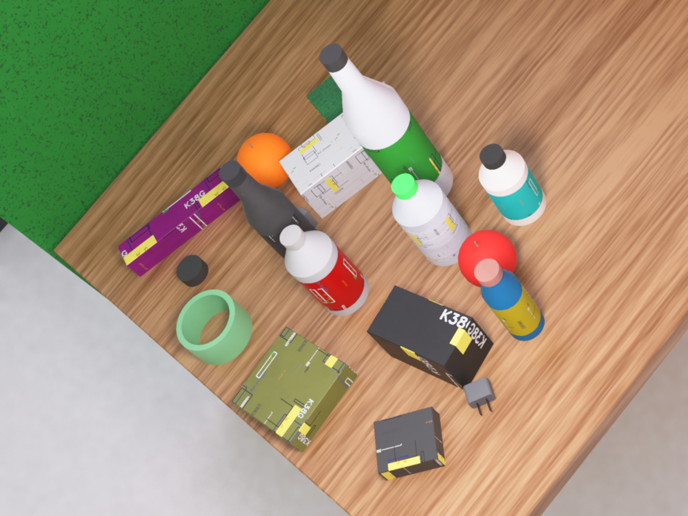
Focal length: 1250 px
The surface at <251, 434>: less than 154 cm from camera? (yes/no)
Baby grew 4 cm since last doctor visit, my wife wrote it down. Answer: No
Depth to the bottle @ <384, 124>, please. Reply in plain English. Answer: The depth of the bottle @ <384, 124> is 153 cm.
